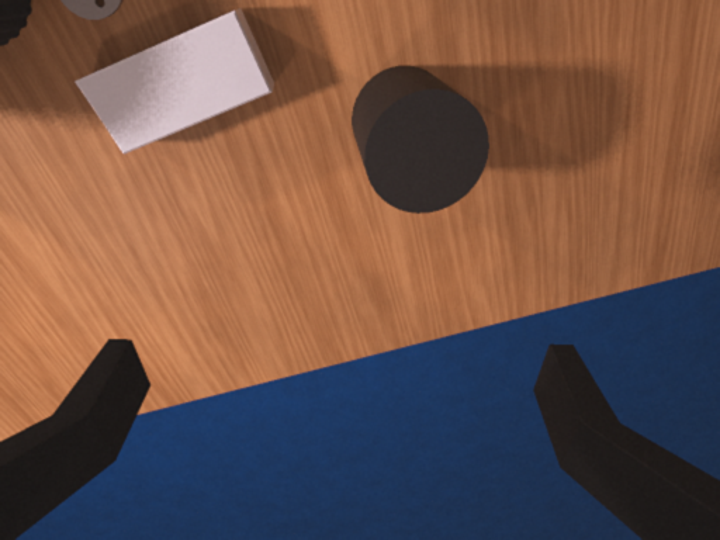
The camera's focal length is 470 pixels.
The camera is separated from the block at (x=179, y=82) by 20 centimeters.
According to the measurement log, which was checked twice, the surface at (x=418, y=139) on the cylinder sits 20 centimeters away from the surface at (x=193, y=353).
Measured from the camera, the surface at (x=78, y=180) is 23 centimeters away.
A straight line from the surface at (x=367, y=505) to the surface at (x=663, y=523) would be 181 centimeters long.
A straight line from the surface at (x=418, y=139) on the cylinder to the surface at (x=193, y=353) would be 20 centimeters long.
